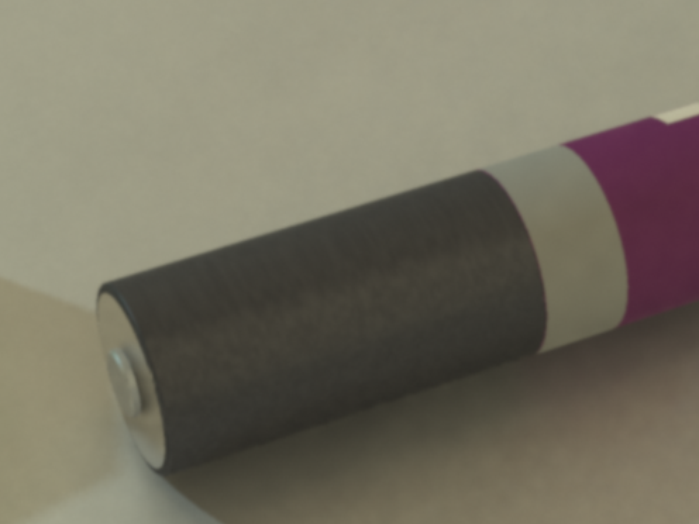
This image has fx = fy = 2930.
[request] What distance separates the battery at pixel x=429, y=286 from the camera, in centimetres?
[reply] about 30.2 centimetres
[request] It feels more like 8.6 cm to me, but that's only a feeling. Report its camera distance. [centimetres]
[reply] about 30.2 centimetres
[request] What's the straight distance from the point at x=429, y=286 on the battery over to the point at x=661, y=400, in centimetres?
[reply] about 3.1 centimetres
